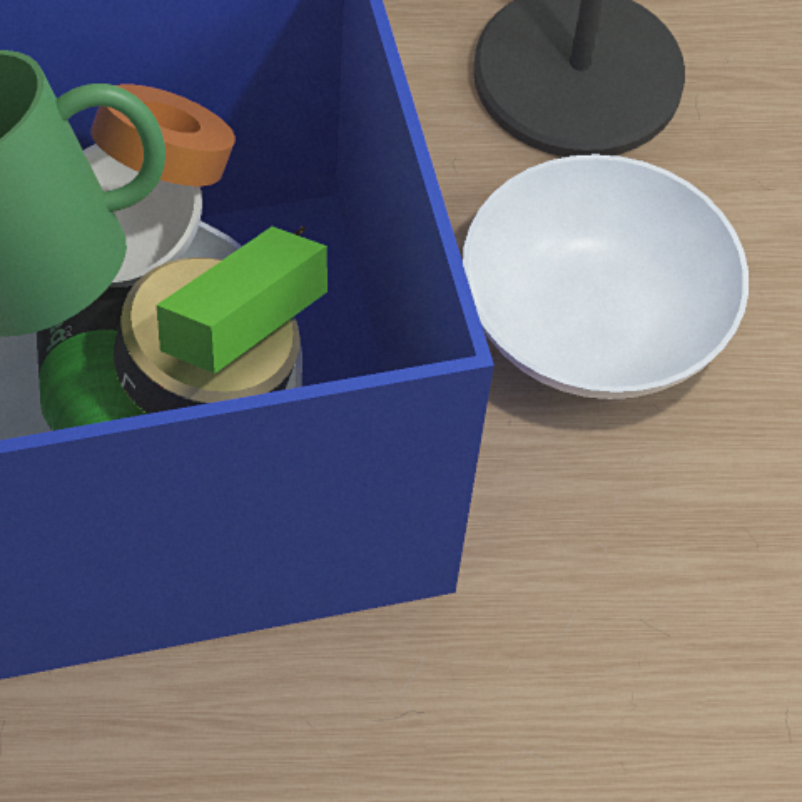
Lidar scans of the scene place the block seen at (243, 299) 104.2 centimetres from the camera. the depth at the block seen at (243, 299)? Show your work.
Depth = 104.2 cm (from the question)
There's nothing to calculate: the depth is 104.2 cm.
